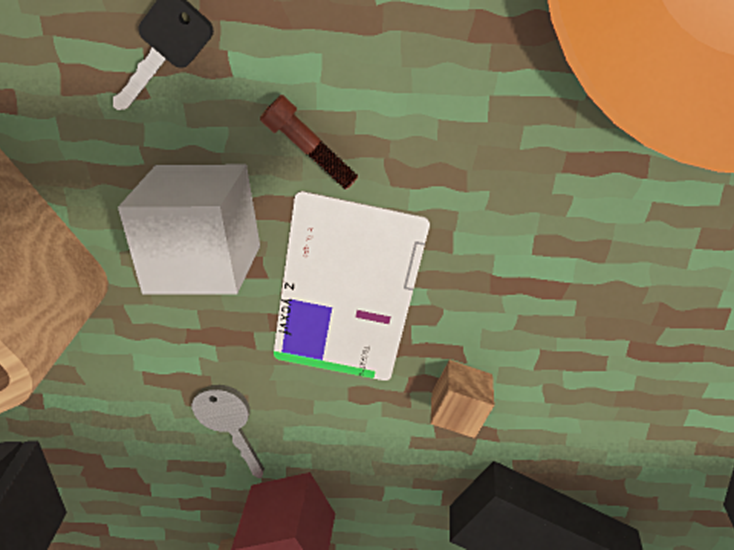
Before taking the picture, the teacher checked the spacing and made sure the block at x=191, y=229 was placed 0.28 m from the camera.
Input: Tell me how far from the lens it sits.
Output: 0.28 m from the camera.
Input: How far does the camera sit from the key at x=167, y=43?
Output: Depth: 0.278 m.
